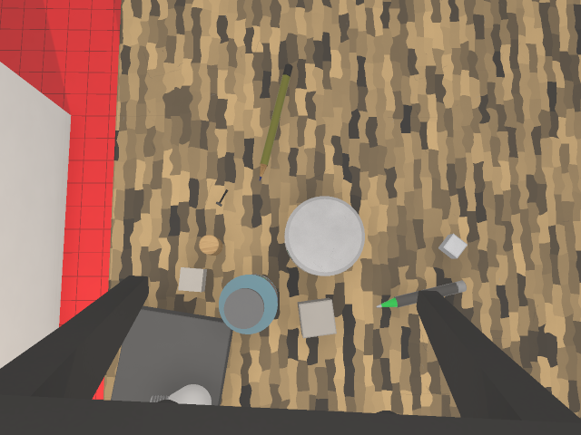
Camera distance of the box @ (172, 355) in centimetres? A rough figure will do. 46
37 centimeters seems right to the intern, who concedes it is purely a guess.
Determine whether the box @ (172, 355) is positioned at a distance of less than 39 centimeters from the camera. No
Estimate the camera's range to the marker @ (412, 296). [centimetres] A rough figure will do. 50
